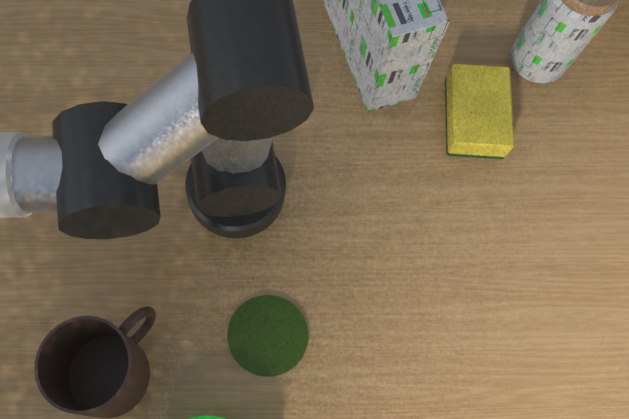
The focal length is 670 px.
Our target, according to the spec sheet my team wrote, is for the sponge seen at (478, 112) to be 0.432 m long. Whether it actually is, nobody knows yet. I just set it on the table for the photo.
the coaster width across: 0.087 m
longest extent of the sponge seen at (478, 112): 0.111 m
